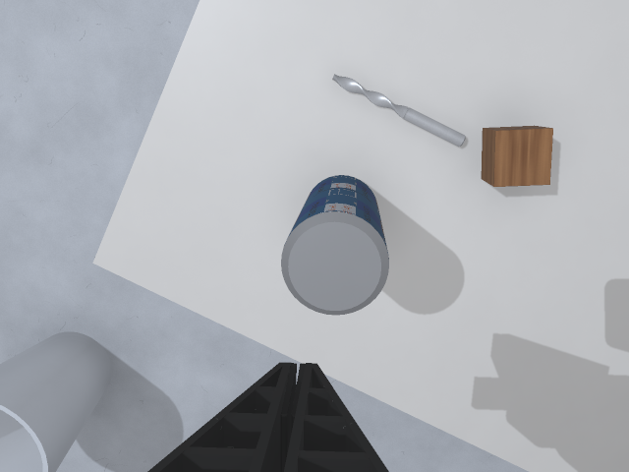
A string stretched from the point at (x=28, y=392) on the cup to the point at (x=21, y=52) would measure 22.9 cm.
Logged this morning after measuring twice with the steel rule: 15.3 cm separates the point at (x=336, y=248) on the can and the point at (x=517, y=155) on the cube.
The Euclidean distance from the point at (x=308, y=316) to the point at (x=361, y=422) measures 10.3 cm.
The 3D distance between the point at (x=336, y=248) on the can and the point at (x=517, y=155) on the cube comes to 15.3 cm.
